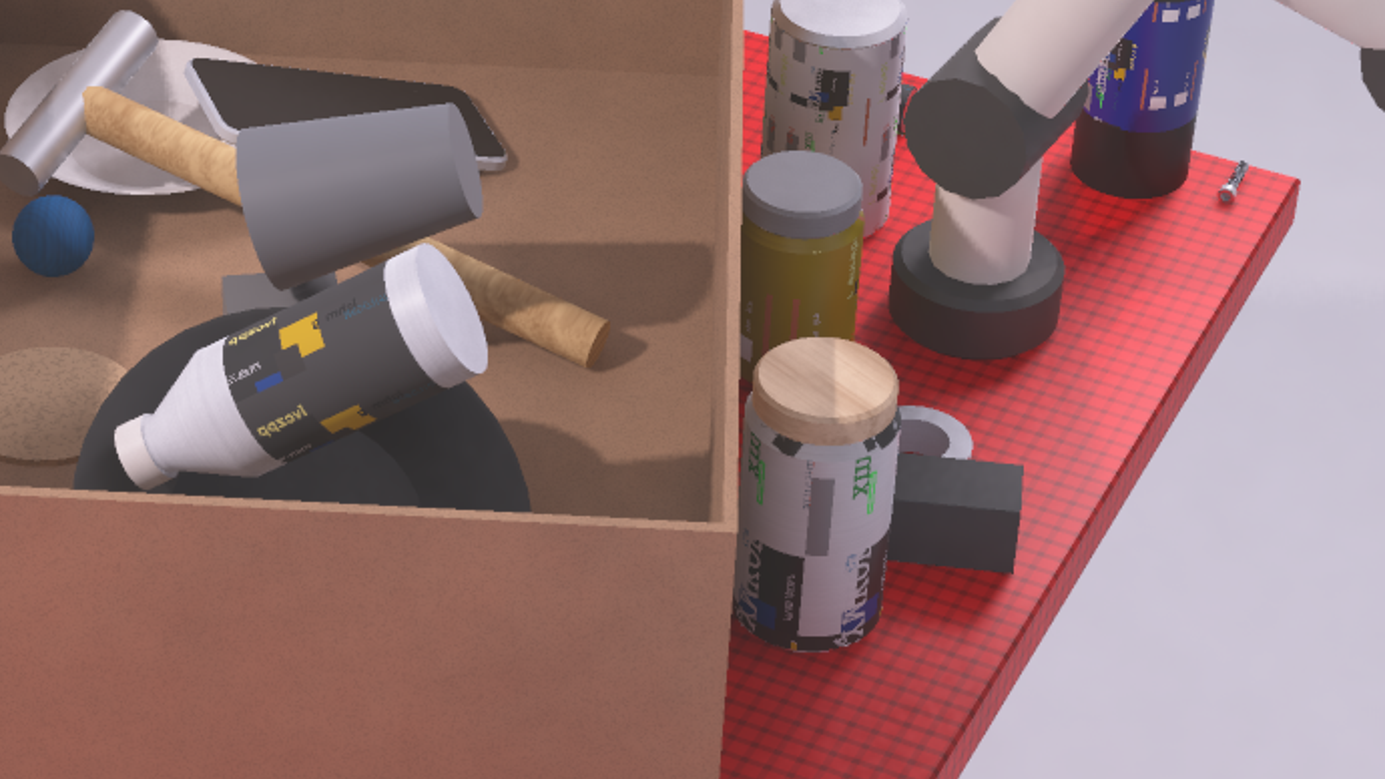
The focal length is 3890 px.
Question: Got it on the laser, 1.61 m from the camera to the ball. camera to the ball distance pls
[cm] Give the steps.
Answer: Depth = 161.0 cm (given)
No estimate is needed, so the answer is 161.0 cm.
